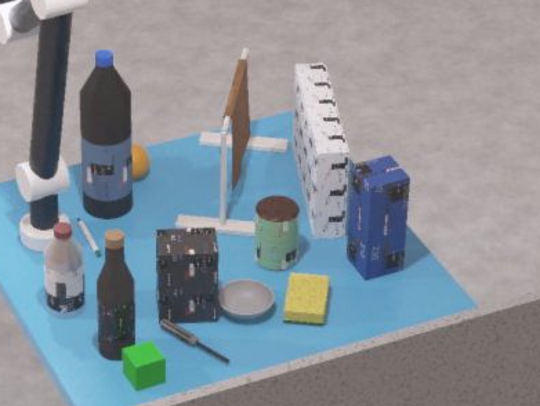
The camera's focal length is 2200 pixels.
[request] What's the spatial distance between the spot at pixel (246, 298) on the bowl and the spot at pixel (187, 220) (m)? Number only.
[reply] 0.23
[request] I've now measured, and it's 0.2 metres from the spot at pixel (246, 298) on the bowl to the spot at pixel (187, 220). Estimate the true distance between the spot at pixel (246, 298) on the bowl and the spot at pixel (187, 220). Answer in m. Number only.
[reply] 0.2
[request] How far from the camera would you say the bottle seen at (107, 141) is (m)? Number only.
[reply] 3.22
